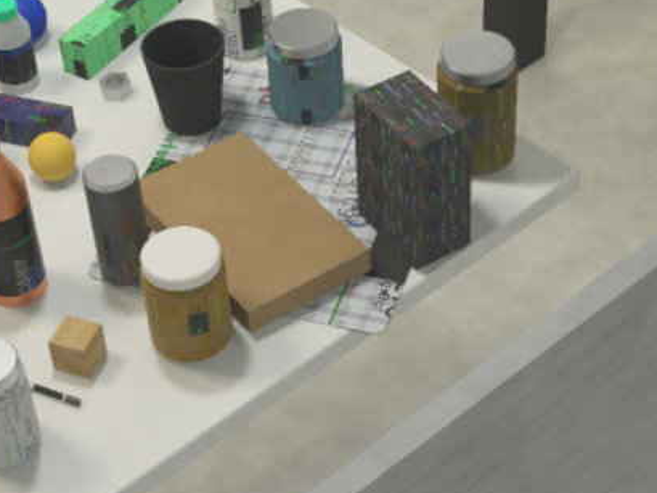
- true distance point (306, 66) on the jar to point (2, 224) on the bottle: 0.38 m.
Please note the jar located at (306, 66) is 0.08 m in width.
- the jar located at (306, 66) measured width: 0.08 m.
